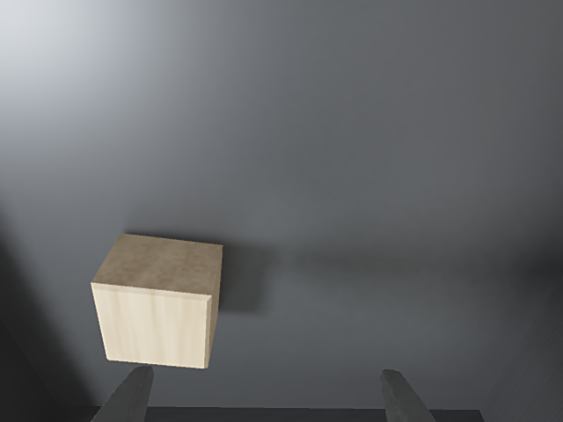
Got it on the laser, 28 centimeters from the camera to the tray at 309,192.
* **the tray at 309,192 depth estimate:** 28 centimeters
